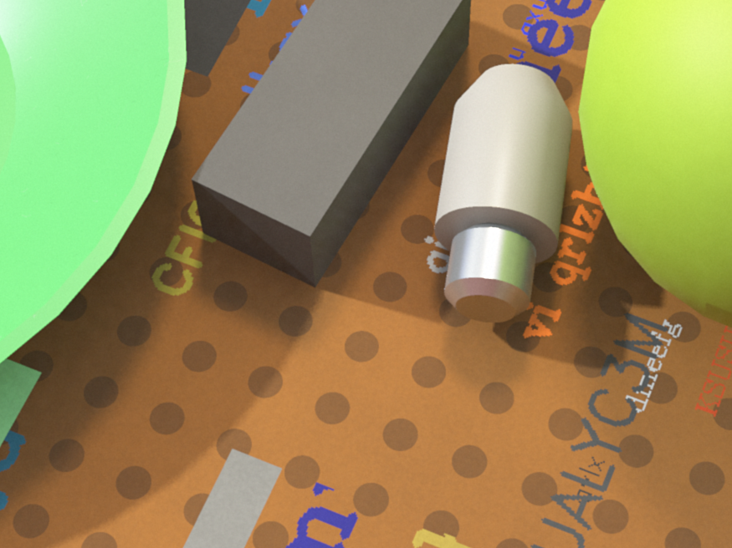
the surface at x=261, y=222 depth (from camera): 31 cm
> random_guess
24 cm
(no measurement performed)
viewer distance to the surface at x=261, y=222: 31 cm
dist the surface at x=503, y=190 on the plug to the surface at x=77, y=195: 7 cm
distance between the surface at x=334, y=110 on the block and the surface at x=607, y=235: 5 cm
